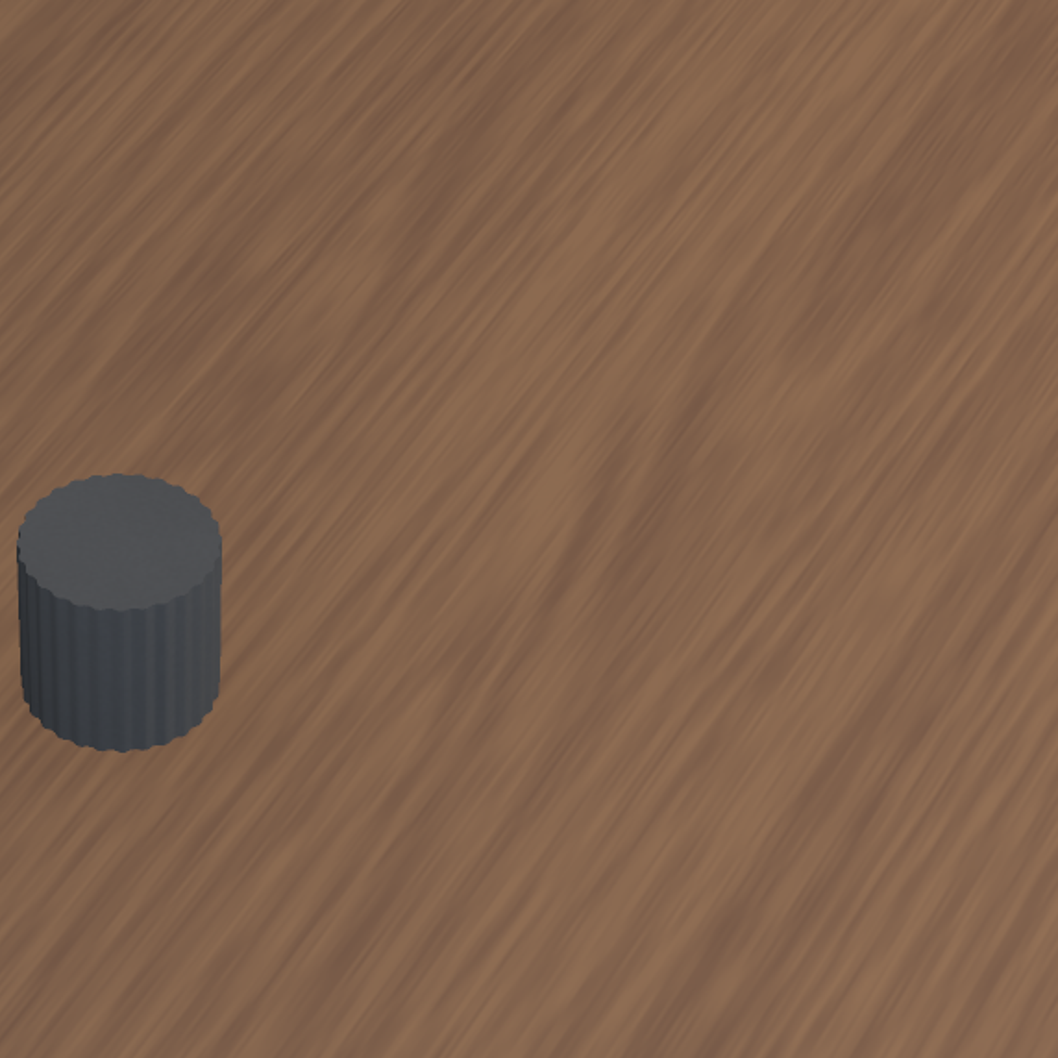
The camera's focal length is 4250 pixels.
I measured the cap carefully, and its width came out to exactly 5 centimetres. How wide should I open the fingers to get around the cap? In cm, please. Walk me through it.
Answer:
Real size = 5.0 cm (given)
There's nothing to calculate: the width is 5.0 cm.
